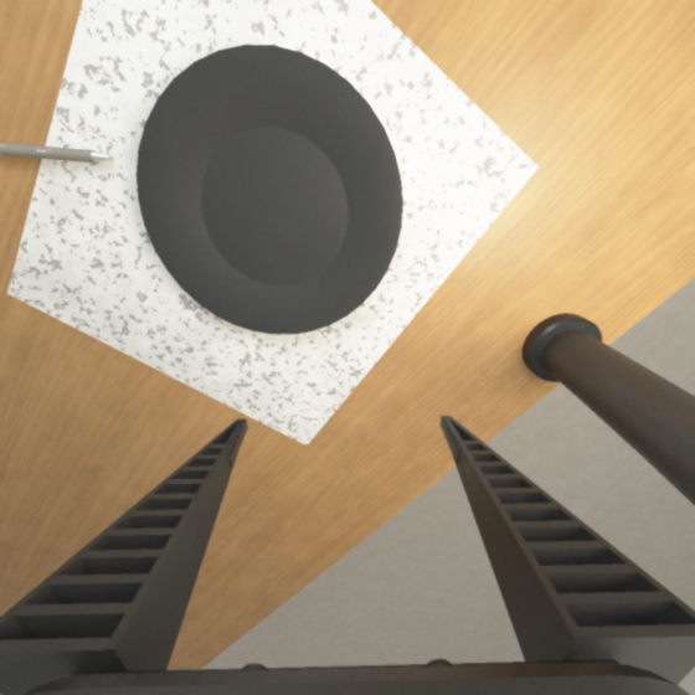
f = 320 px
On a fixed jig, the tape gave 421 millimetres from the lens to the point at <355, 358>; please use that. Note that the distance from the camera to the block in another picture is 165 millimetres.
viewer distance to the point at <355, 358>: 421 millimetres
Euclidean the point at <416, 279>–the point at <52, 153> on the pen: 386 millimetres
